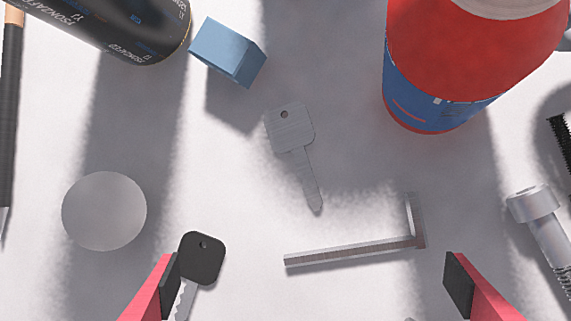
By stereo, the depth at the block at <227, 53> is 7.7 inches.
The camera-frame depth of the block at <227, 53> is 7.7 inches.
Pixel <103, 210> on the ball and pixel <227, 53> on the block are 3.4 inches apart.
